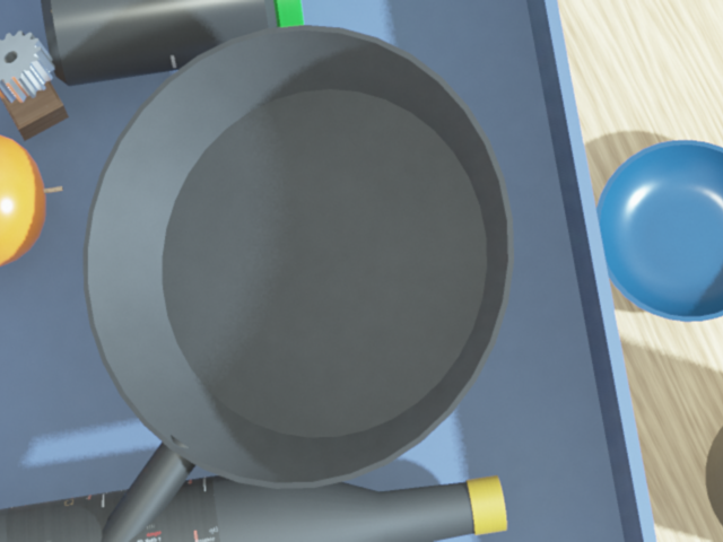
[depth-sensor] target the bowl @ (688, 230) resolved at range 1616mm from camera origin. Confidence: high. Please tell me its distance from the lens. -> 1616mm
